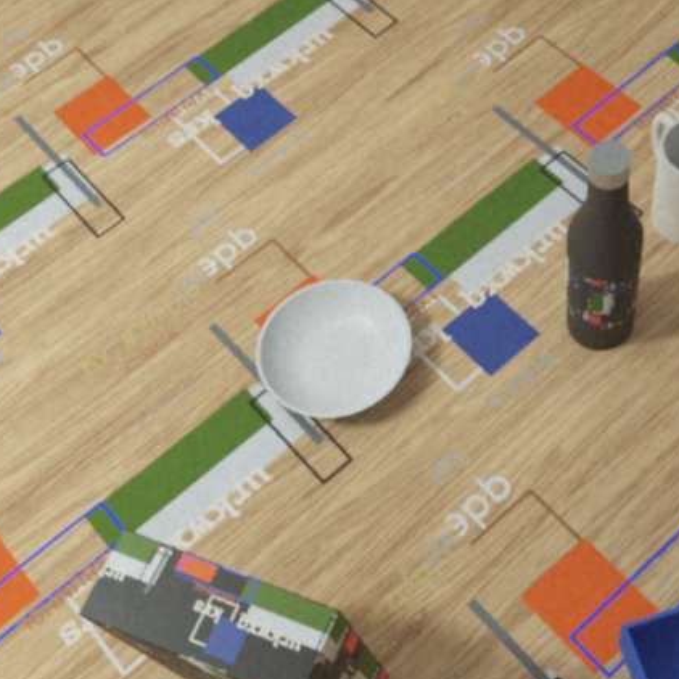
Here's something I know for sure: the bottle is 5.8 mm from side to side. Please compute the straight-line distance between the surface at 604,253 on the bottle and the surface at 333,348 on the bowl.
27.8 cm
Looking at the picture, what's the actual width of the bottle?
5.8 mm can't be right. It looks like about 5.8 cm.
